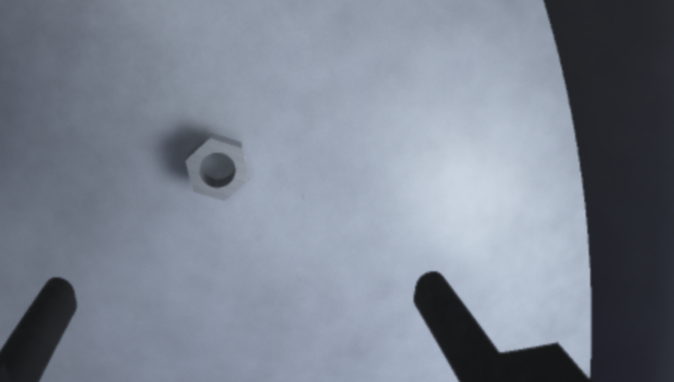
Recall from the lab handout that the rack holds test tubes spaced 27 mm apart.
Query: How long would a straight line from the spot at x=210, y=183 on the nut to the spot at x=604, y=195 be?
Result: 331 mm or so.
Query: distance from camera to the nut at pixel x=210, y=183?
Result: I'd say 205 mm.
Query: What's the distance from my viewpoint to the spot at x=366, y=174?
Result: Estimated at 231 mm.
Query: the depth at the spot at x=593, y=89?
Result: Looks like 321 mm.
